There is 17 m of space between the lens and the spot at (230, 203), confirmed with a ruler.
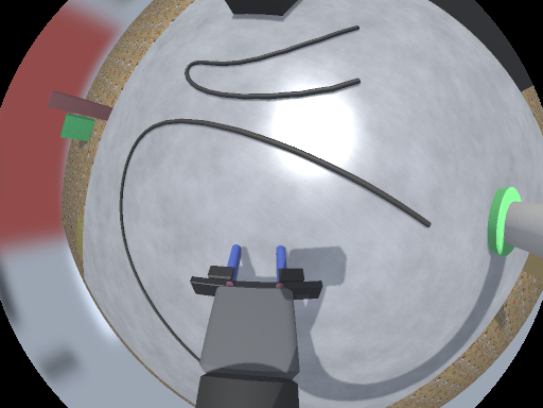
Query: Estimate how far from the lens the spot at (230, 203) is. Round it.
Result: 17 m can't be right. It looks like about 17 centimeters.
